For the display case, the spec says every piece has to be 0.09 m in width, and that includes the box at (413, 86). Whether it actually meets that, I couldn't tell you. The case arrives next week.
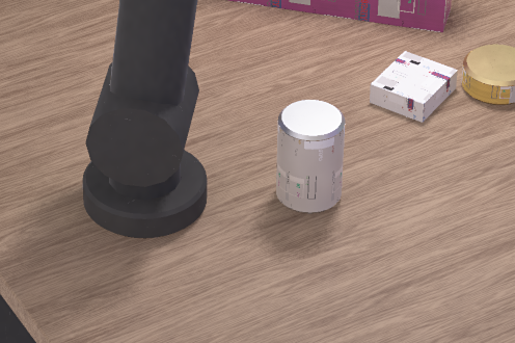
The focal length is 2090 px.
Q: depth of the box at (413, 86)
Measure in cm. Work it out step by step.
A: True span ≈ 8.1 cm
Opposite edges: (381, 74), (445, 98)
Span in the image = √((445 - 381)² + (98 - 74)²) = 68 px
Depth = focal length · true span / span in the image = 2090 · 8.1 / 68 = 249.0 cm
